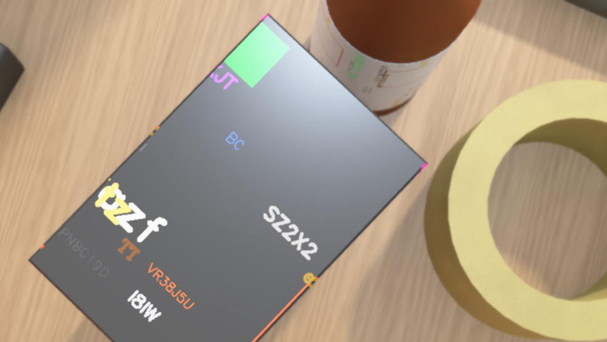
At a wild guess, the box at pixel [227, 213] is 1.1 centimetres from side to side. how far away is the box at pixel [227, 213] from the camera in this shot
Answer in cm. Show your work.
Physical span ≈ 6.2 cm
Edges: (148, 136), (308, 289)
Span in the image = sqrt((308 - 148)^2 + (289 - 136)^2) = 221 px
Focal length ≈ 870 px
Distance = focal length * physical span / span in the image = 870 * 6.2 / 221 = 24.4 cm
